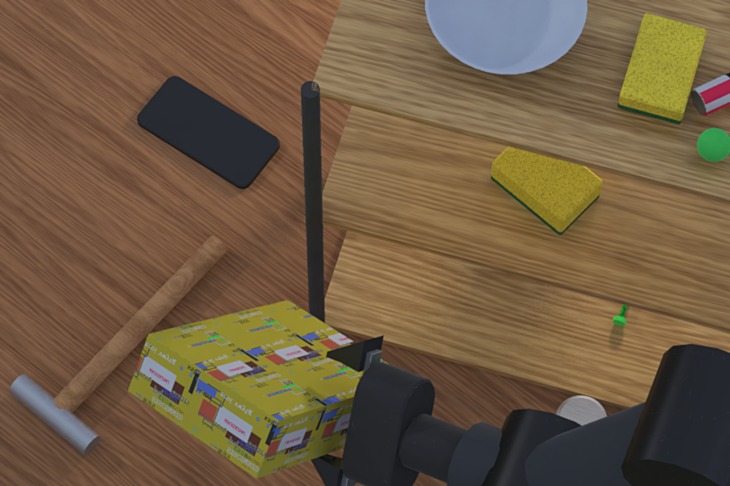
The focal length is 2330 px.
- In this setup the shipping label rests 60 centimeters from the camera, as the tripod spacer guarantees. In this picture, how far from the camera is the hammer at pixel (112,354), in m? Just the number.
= 2.52
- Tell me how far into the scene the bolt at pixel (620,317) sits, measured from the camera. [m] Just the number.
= 2.54
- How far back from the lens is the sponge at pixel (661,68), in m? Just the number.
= 2.05
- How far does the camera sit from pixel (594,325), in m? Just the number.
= 2.55
